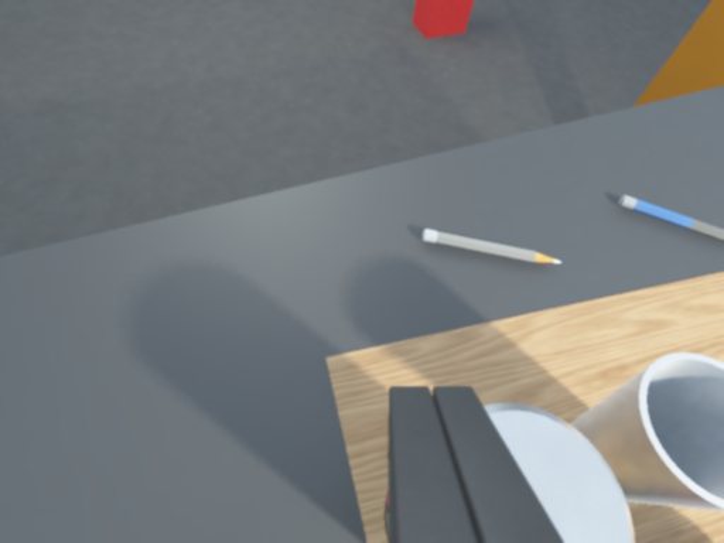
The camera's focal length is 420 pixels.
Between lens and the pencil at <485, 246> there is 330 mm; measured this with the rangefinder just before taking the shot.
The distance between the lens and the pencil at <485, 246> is 330 mm.
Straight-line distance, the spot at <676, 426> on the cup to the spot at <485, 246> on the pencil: 163 mm.
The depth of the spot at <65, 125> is 1519 mm.
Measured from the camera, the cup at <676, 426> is 232 mm away.
